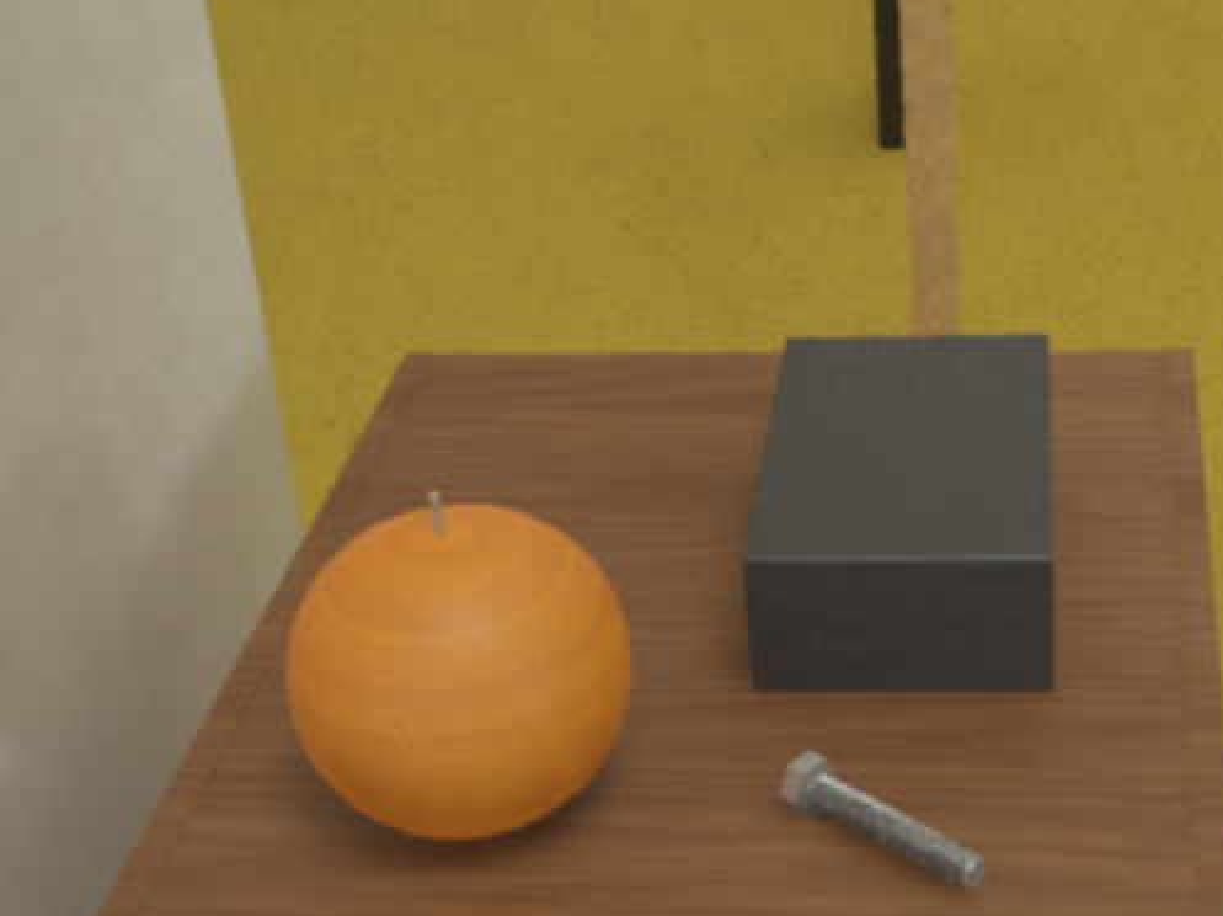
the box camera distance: 23 inches
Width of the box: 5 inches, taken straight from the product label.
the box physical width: 5 inches
